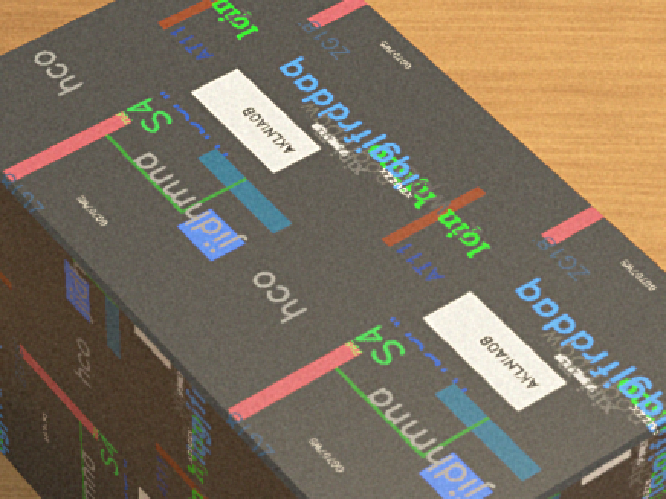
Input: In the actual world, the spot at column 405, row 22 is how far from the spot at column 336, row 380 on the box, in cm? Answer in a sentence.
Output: The distance from the spot at column 336, row 380 on the box to the spot at column 405, row 22 is 17.1 centimetres.
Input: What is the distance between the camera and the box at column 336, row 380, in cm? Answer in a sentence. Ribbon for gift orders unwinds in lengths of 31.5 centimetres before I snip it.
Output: The box at column 336, row 380 has a depth from the camera of 43.9 centimetres.
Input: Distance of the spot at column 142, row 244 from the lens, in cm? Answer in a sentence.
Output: The camera is separated from the spot at column 142, row 244 by 45.5 centimetres.
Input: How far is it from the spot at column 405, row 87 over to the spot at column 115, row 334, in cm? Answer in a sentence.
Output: The spot at column 405, row 87 and the spot at column 115, row 334 are 6.4 centimetres apart.
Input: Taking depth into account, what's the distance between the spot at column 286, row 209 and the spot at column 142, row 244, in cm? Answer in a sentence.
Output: Taking depth into account, the spot at column 286, row 209 and the spot at column 142, row 244 are 2.3 centimetres apart.
